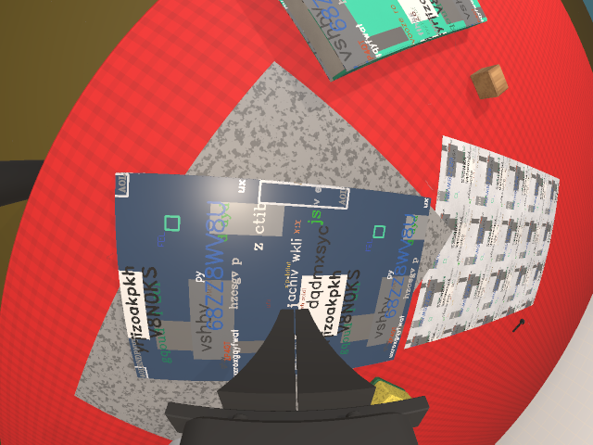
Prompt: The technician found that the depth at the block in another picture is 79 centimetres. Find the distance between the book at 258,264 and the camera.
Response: About 18 centimetres.

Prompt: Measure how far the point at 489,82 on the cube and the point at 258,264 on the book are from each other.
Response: About 25.9 centimetres.

